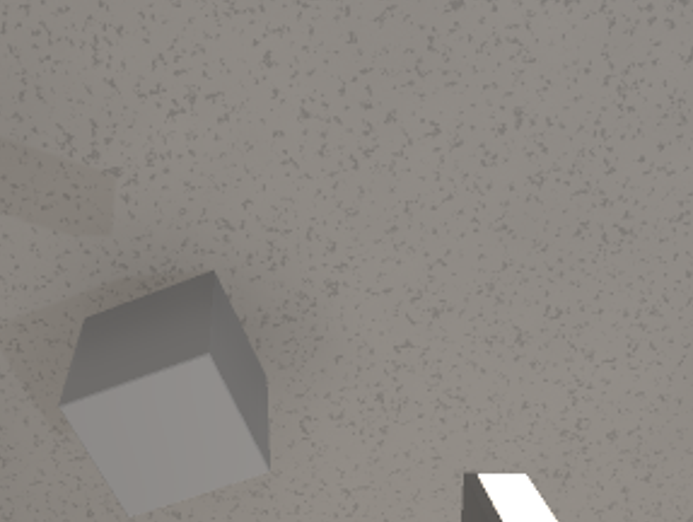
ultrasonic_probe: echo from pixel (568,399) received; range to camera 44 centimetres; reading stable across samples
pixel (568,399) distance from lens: 44 centimetres
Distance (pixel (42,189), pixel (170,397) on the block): 10 centimetres
